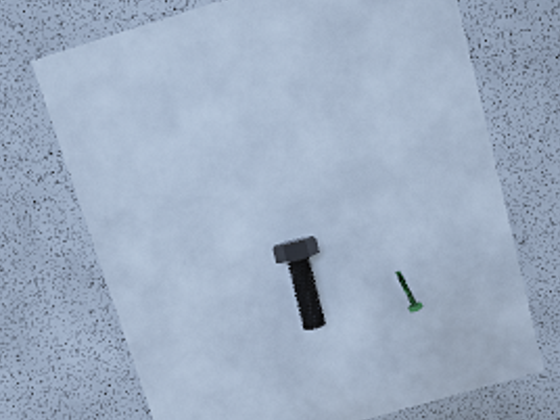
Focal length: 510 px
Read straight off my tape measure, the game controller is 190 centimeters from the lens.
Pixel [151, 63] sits 42.3 centimeters from the camera.
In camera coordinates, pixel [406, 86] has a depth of 42.2 centimeters.
